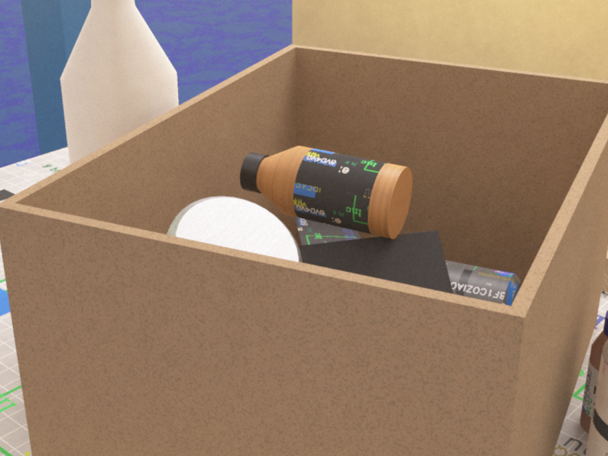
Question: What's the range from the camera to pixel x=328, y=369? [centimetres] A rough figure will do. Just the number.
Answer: 48

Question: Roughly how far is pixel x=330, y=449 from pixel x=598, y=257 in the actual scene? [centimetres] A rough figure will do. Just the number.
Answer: 33

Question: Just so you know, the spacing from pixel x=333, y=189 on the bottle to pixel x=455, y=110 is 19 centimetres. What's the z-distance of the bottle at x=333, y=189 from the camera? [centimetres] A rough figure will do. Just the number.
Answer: 67

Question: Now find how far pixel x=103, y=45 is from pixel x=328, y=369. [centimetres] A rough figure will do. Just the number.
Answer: 33

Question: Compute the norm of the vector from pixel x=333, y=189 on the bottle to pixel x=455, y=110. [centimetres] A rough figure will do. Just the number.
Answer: 19

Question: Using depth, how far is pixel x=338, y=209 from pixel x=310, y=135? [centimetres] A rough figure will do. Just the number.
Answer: 22

